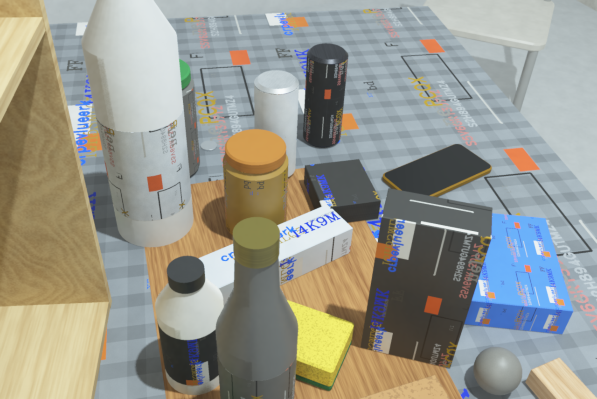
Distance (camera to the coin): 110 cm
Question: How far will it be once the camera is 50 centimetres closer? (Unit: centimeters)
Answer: It works out to 60 centimetres.

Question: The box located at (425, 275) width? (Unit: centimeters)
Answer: 11 centimetres

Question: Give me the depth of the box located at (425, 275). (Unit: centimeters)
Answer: That's 68.1 centimetres.

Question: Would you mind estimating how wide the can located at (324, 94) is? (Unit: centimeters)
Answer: 6.5 centimetres

